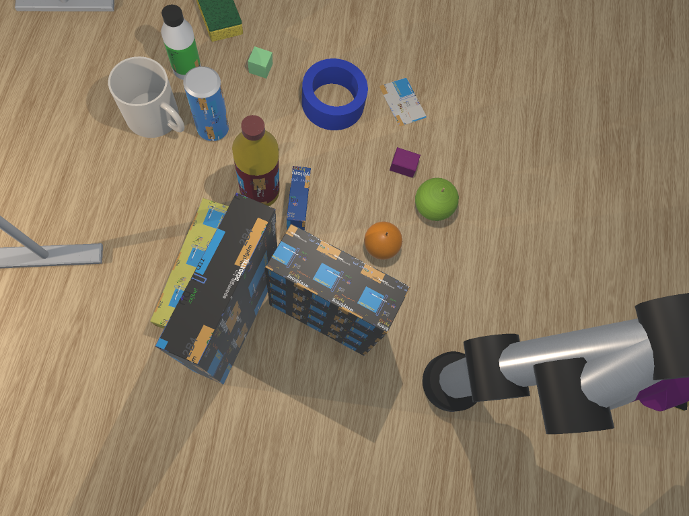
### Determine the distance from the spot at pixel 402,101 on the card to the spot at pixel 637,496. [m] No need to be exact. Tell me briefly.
About 0.73 meters.

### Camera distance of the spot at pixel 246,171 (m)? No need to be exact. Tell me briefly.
It's 0.78 meters away.

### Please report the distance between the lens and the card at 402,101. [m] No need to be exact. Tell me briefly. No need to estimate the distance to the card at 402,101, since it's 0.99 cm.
About 0.99 meters, going by the photo. Is 0.99 cm a typo?

